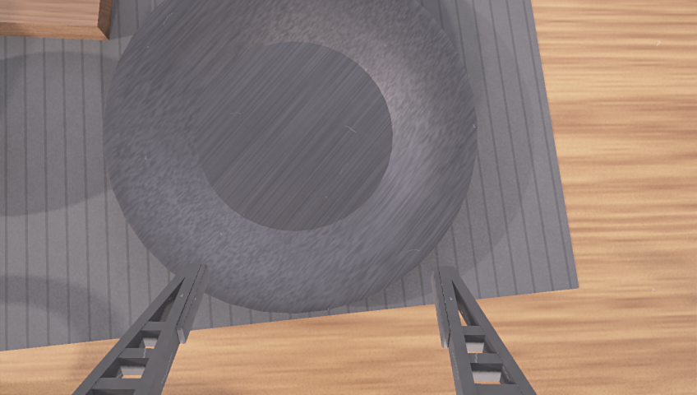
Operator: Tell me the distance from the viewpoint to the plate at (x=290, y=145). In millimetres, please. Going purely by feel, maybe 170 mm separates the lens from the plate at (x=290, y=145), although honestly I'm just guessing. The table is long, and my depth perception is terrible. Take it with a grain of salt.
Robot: Approximately 235 mm.
